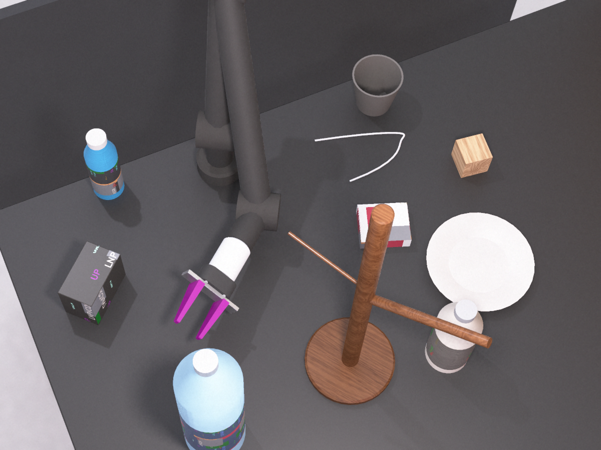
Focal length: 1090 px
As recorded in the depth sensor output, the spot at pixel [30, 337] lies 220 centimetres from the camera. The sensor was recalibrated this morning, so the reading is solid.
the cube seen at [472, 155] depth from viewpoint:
148 centimetres
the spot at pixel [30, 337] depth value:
220 centimetres
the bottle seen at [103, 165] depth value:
140 centimetres
